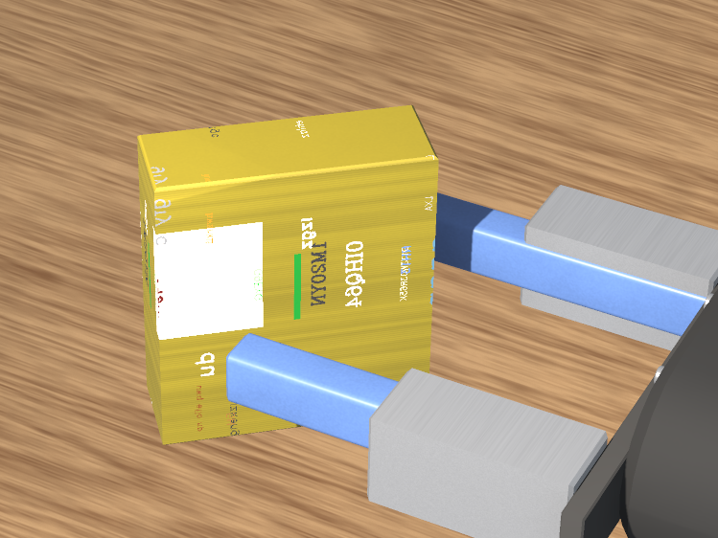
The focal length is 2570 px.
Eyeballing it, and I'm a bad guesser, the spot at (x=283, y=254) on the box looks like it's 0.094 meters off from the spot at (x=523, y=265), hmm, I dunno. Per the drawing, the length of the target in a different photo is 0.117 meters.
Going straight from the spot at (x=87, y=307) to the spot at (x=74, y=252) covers 0.059 meters.
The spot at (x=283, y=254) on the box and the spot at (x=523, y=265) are 0.07 meters apart.
